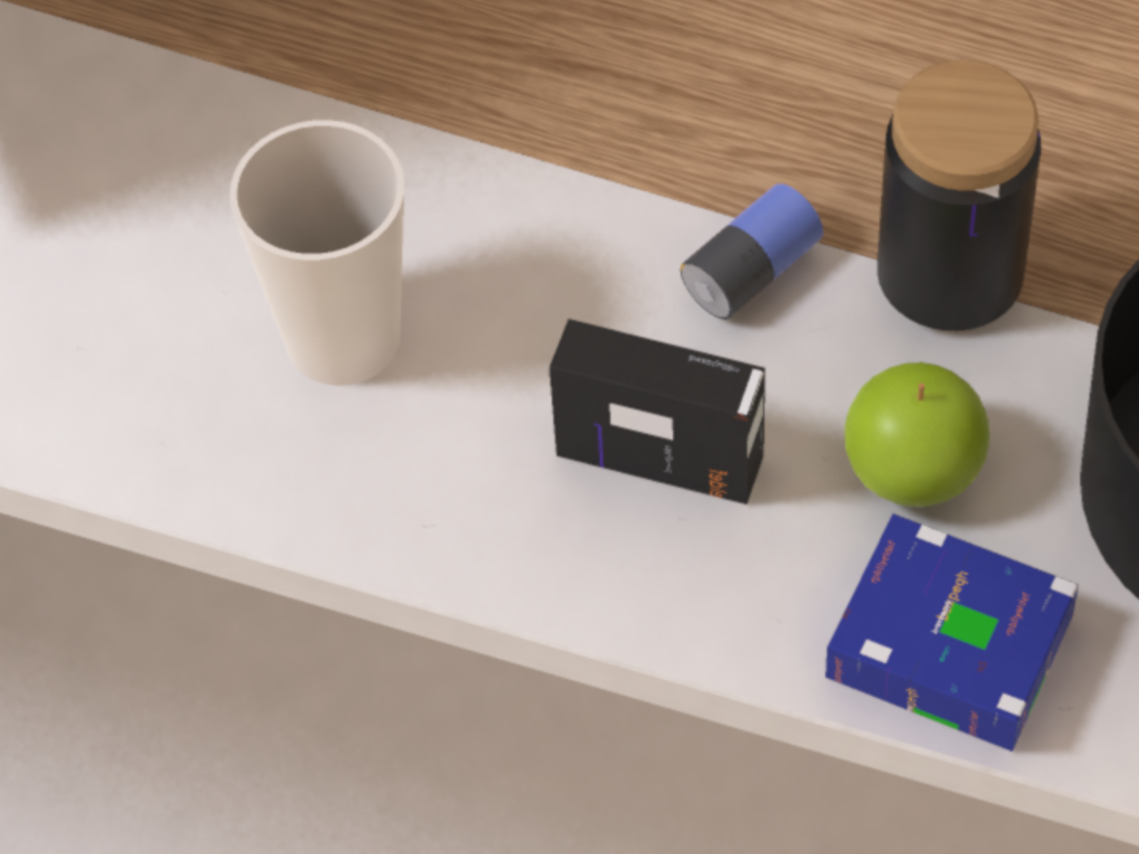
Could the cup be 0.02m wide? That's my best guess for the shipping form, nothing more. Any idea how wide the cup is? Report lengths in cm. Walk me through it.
Distance ≈ 136.6 cm
Endpoints: (249, 252), (401, 252)
Span in the image = 401 - 249 = 152 px
Focal length ≈ 3230 px
Physical span = distance * span in the image / focal length = 136.6 * 152 / 3230 = 6.4 cm
